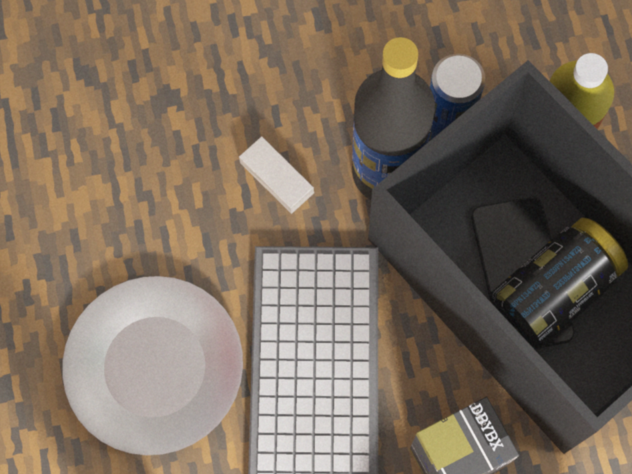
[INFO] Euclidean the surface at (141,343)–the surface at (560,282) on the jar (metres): 0.4
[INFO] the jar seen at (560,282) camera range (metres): 1.2
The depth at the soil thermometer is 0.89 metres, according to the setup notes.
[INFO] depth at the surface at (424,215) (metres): 1.3
